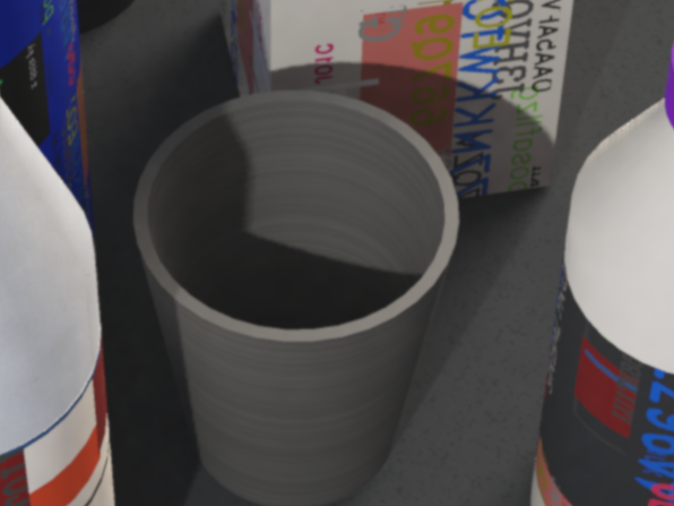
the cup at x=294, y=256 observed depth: 64.8 centimeters
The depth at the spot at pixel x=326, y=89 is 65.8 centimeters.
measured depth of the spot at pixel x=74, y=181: 60.2 centimeters
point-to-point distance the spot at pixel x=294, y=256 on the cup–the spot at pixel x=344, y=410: 5.7 centimeters
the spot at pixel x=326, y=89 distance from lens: 65.8 centimeters
